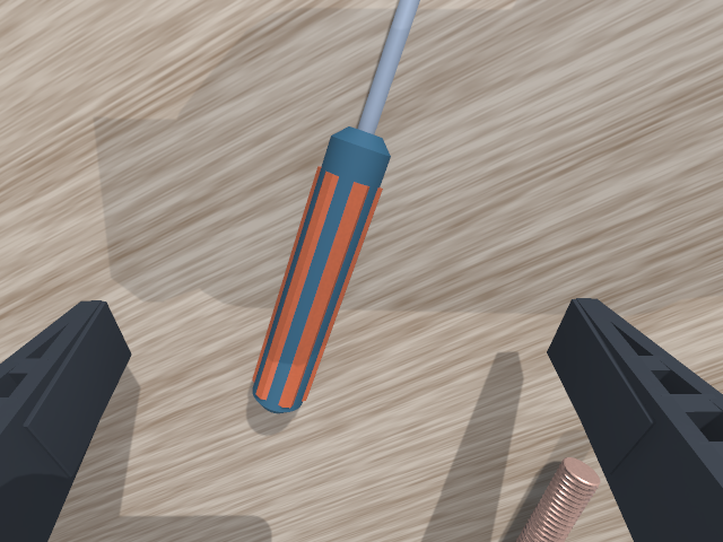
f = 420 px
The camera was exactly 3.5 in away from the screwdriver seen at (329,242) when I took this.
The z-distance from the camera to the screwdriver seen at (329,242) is 3.5 in.
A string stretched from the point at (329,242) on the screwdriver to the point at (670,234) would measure 3.3 in.
